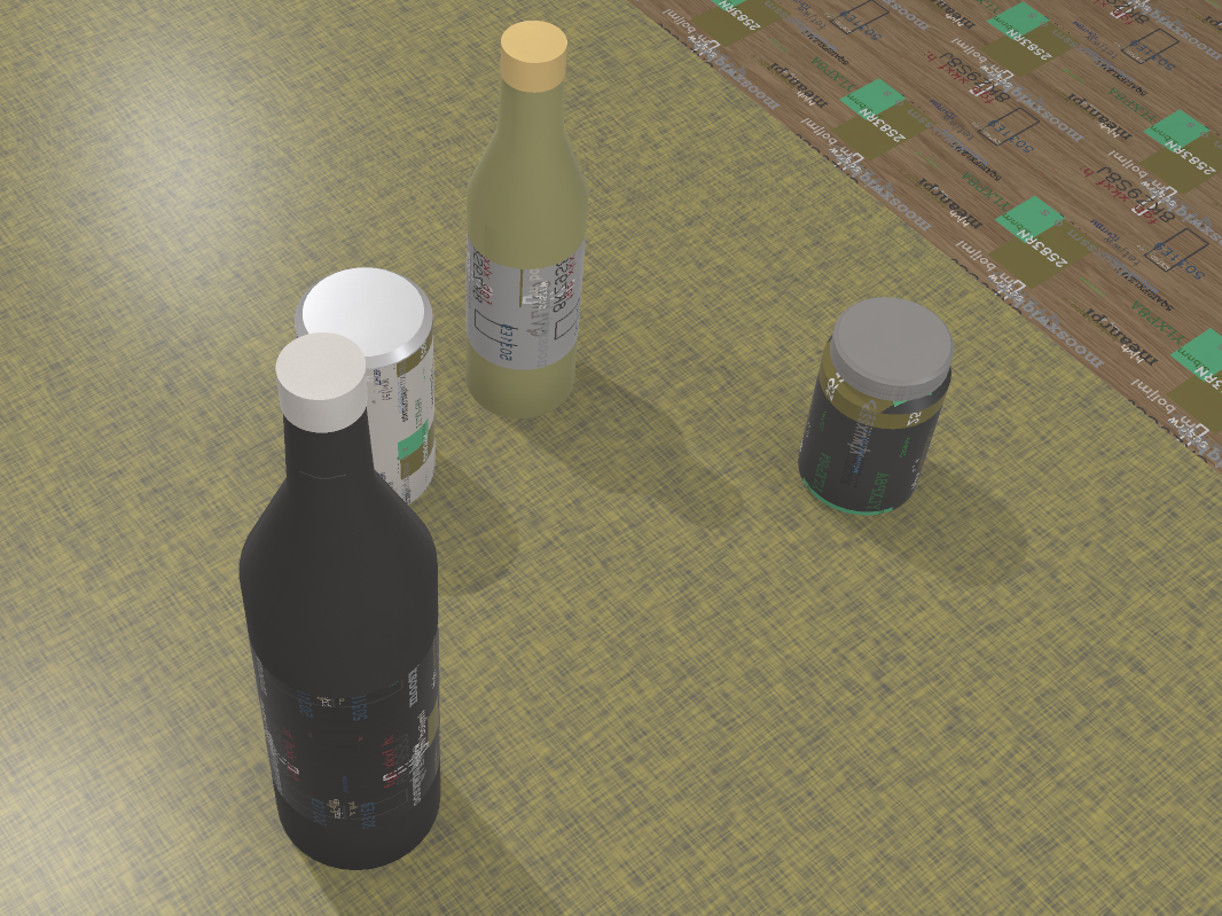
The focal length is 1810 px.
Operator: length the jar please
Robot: Approx. 11.5 cm
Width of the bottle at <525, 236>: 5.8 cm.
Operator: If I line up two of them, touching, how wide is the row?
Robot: 11.6 cm
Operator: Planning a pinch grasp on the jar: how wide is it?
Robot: Approx. 6.1 cm
